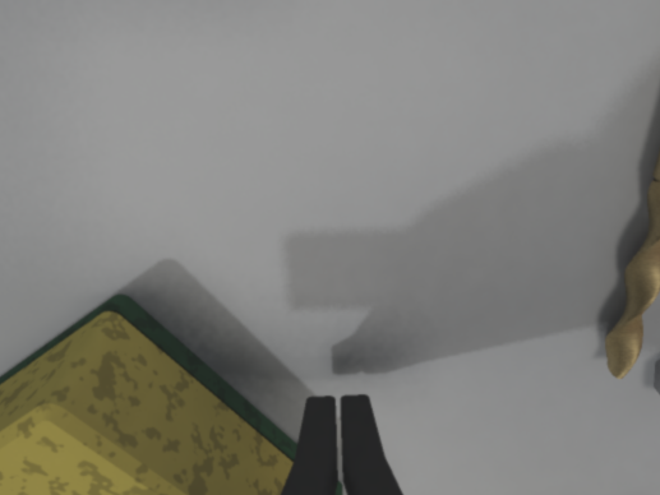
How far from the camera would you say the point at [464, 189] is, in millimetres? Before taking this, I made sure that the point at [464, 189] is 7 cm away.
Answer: 70 mm
